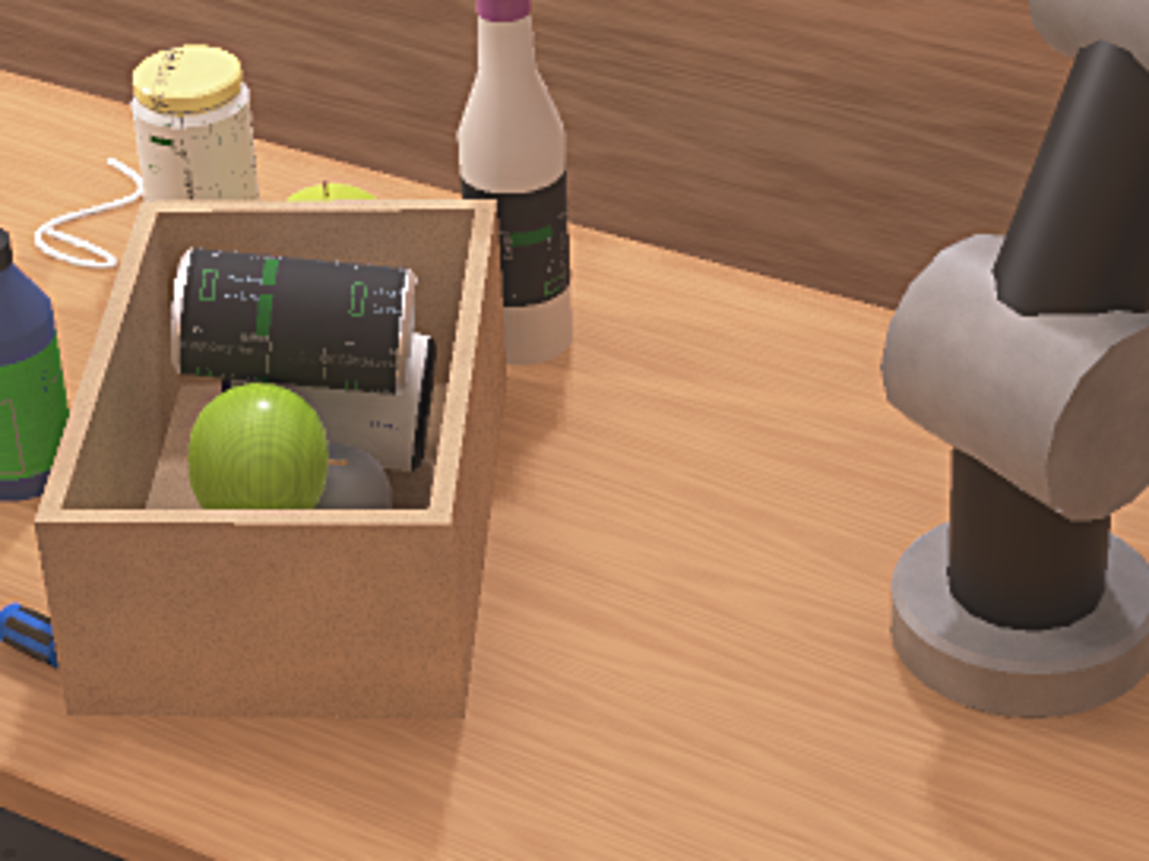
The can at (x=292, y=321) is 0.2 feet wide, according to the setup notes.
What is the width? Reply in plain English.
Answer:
The physical width of the can at (x=292, y=321) comes out to 0.2 feet.
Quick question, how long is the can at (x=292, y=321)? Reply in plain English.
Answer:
Along its longest axis, the can at (x=292, y=321) measures 0.4 feet.
